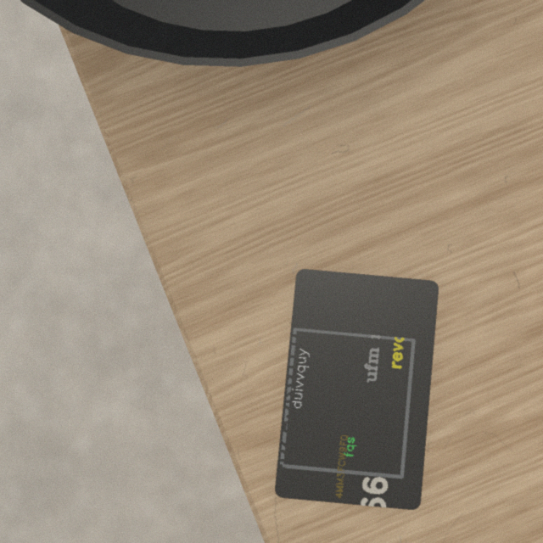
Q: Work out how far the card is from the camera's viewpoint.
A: 613 millimetres
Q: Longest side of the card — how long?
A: 85 millimetres
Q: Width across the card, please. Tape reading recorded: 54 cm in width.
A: Roughly 54 millimetres. The 54 cm figure must have the wrong number or unit.
